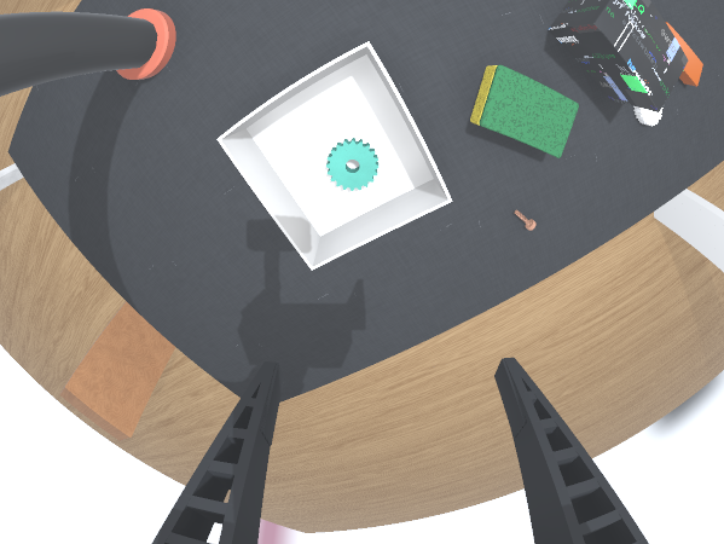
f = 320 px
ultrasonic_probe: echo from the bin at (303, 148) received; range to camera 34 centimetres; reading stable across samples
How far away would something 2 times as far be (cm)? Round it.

68

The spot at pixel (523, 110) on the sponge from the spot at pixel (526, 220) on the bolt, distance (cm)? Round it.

15

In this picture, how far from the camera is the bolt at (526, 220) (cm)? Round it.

38

